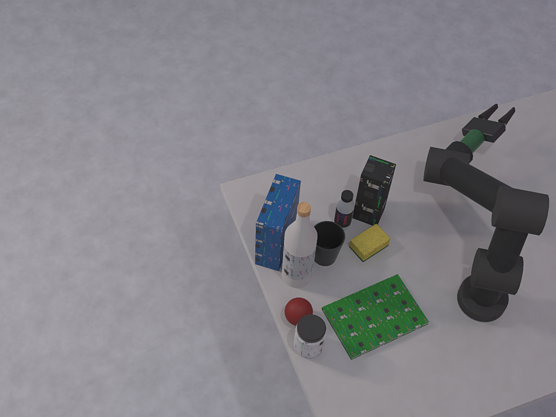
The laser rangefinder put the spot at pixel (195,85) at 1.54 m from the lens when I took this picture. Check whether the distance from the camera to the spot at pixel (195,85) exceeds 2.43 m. No.
